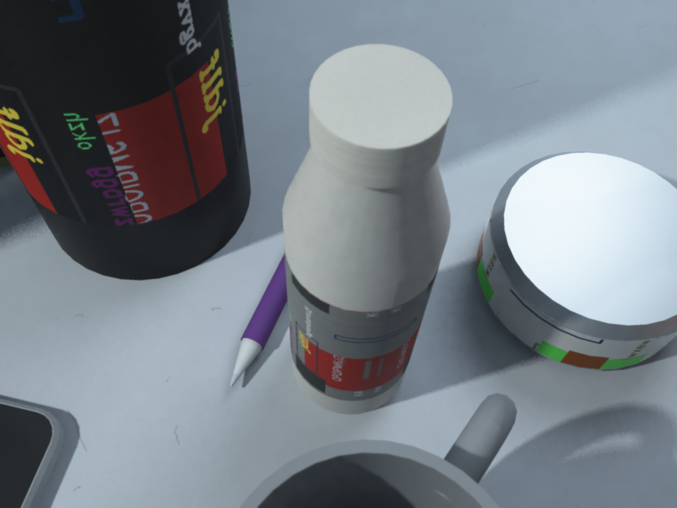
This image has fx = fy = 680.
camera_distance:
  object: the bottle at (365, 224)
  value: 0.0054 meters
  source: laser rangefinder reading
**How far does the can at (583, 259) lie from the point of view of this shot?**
~0.248 meters

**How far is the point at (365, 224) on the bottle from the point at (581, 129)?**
~0.213 meters

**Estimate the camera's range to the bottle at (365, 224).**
Roughly 0.155 meters. The 0.0054 meters figure must have the wrong number or unit.

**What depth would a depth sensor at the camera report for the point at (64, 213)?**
~0.242 meters

